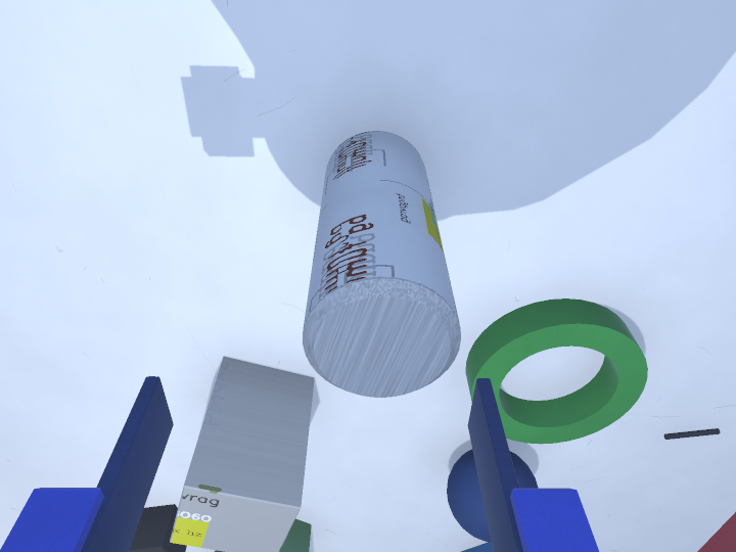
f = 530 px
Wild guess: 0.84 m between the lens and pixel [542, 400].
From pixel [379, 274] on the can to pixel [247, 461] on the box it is 0.189 m.
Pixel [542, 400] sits 0.387 m from the camera.
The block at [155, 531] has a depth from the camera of 0.444 m.
